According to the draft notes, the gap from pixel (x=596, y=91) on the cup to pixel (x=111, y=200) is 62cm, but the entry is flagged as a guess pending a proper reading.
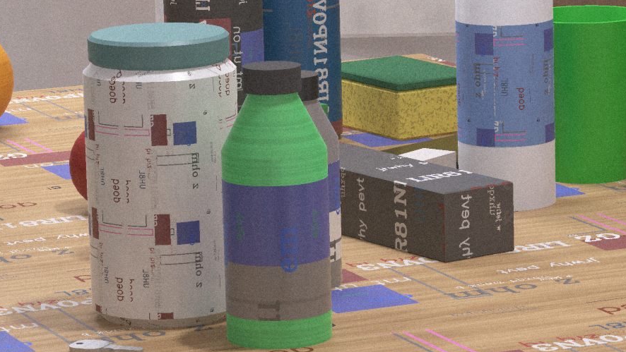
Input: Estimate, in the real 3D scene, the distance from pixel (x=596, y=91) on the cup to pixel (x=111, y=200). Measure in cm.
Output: Approximately 45cm
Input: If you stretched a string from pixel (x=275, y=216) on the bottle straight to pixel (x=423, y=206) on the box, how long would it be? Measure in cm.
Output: Approximately 23cm
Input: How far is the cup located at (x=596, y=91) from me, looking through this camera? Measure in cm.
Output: Approximately 211cm
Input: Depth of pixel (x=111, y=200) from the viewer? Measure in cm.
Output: Approximately 177cm
